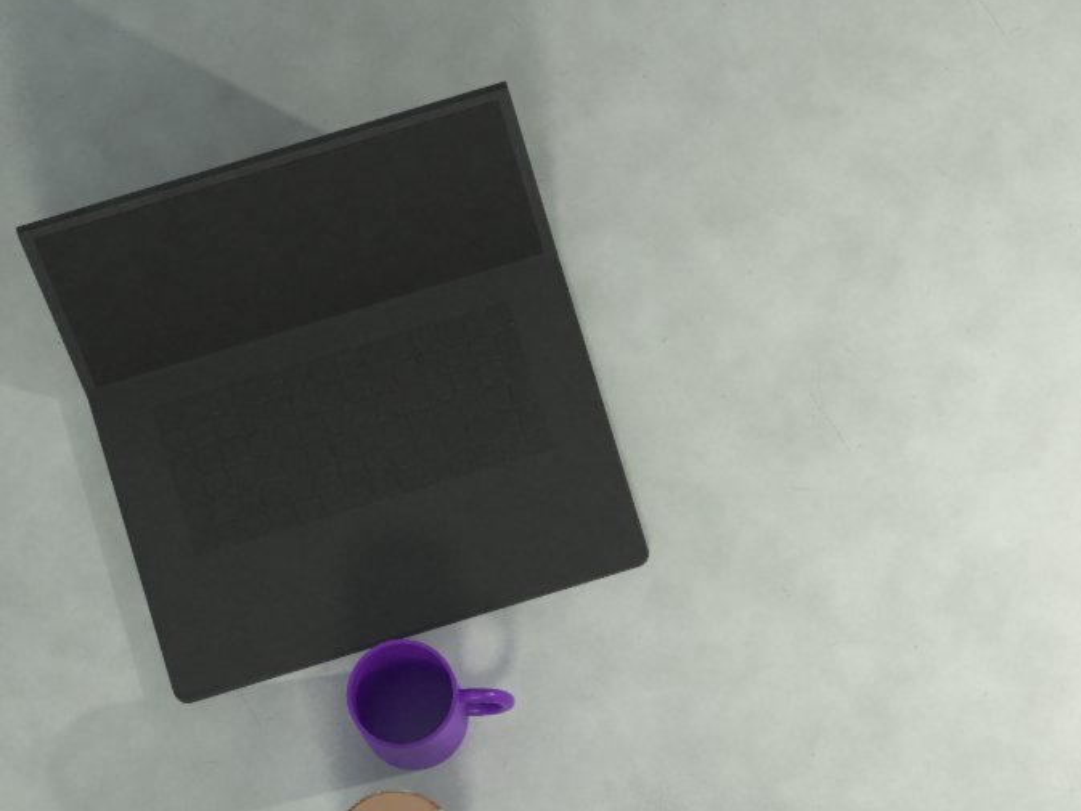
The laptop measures 0.35 m across.
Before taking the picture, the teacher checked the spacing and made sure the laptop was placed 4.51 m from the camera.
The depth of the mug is 4.48 m.
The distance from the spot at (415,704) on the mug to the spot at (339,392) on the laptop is 0.22 m.
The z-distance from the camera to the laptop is 4.51 m.
